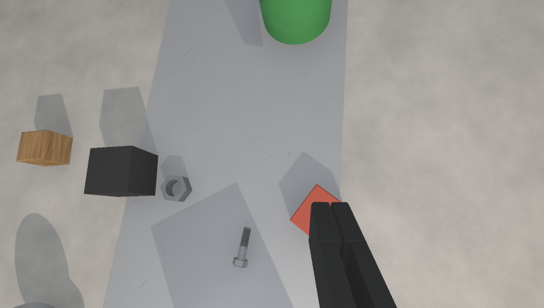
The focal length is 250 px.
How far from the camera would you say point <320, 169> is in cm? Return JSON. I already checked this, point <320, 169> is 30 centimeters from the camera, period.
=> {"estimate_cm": 30}
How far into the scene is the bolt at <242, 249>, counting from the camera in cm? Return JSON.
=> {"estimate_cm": 28}
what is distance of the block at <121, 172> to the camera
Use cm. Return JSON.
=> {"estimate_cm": 28}
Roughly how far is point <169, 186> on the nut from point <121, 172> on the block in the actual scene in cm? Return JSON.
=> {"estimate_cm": 6}
